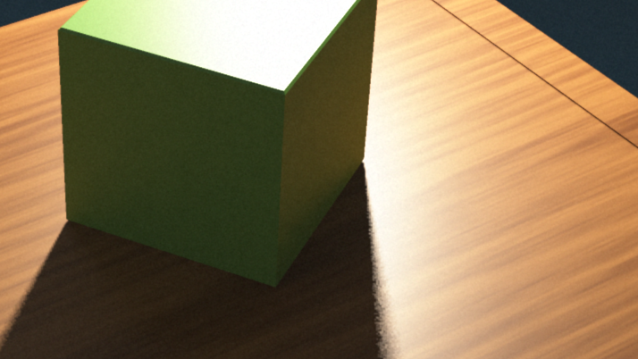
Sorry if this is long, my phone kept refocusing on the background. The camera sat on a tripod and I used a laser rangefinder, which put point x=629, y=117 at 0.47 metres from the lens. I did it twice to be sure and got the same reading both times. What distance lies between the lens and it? 0.47 metres, going by the figure you gave.
